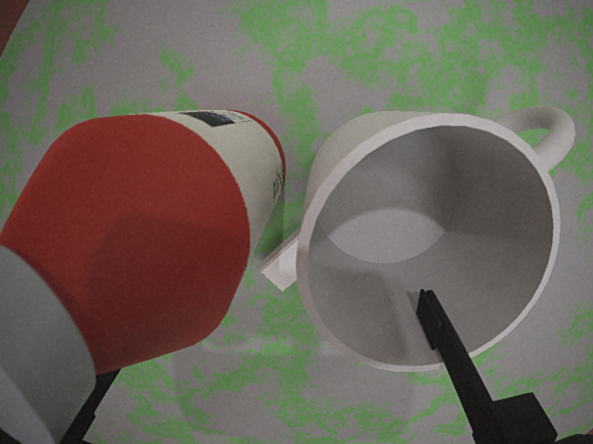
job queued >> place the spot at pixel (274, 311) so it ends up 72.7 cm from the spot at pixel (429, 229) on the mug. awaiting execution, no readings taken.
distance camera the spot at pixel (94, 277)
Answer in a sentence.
The spot at pixel (94, 277) sits about 4.1 cm away.

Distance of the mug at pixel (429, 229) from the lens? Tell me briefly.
16.1 cm, roughly.

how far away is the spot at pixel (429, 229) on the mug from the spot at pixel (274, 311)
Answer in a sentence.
That's roughly 10.1 cm.

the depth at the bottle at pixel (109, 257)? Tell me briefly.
Roughly 4.3 cm from the viewpoint.

